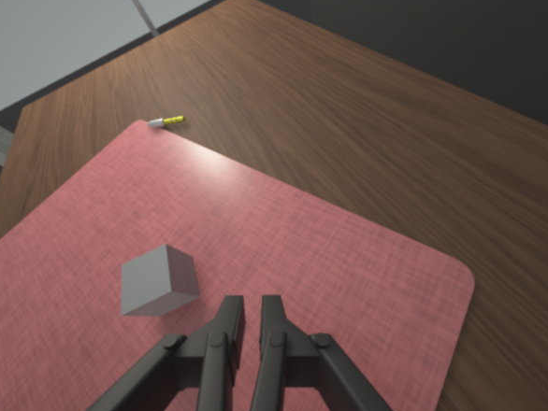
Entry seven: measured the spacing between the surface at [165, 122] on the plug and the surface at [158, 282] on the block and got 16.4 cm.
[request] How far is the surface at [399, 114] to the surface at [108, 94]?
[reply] About 34.5 cm.
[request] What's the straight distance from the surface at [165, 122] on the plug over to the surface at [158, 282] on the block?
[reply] 16.4 cm.
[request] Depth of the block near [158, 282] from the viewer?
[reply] About 9.7 cm.
